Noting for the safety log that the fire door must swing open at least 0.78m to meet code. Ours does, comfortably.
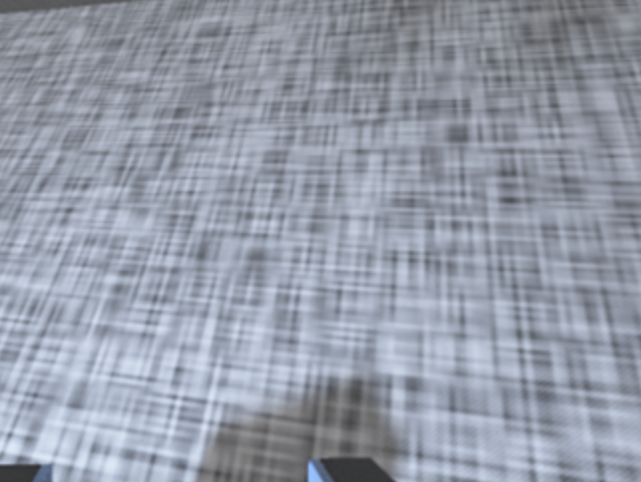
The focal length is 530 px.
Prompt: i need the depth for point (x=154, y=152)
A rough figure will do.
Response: 0.39m.

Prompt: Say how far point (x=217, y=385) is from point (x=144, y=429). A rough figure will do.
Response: 0.04m.

